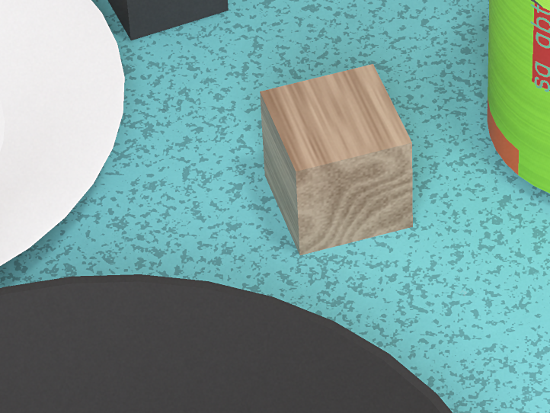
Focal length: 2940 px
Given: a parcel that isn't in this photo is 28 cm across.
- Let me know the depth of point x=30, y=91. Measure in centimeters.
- 100 cm
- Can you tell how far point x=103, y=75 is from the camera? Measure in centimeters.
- 99 cm
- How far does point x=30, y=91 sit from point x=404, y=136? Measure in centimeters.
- 14 cm
